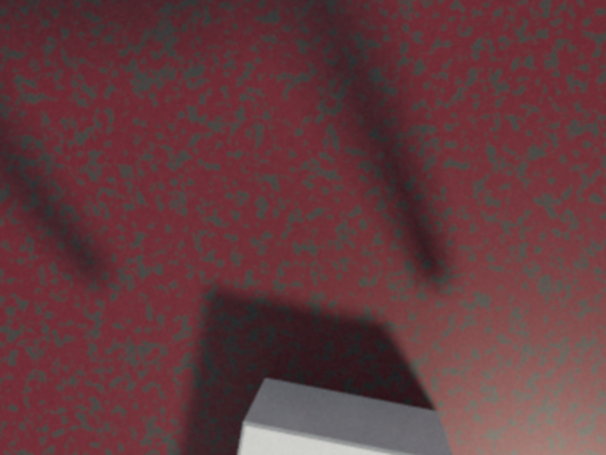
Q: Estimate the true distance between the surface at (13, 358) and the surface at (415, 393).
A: 0.125 m.
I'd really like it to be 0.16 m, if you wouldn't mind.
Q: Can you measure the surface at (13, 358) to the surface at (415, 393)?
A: 0.125 m.
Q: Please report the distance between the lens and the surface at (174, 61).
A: 0.199 m.
